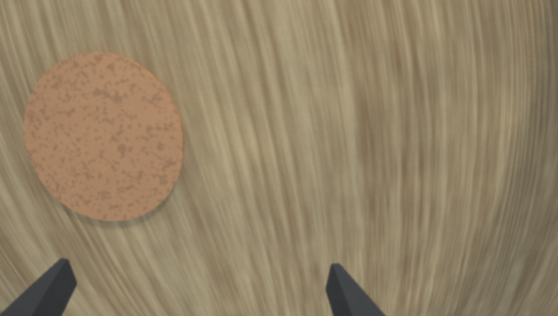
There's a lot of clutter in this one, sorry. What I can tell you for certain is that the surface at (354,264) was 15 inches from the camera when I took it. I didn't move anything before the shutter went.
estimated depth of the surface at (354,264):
15 inches
